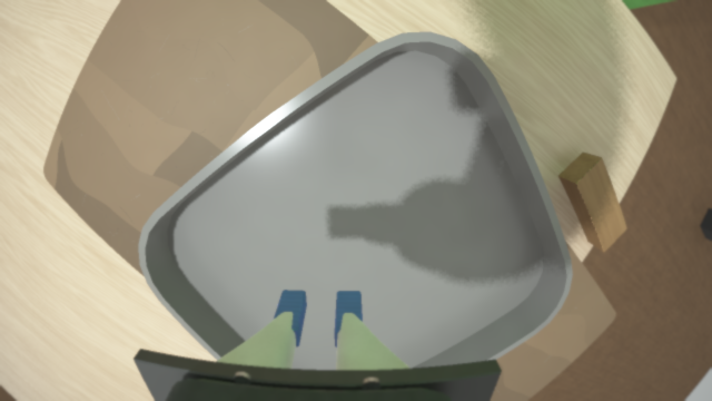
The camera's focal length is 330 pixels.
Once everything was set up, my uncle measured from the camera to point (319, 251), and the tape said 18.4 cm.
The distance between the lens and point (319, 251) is 18.4 cm.
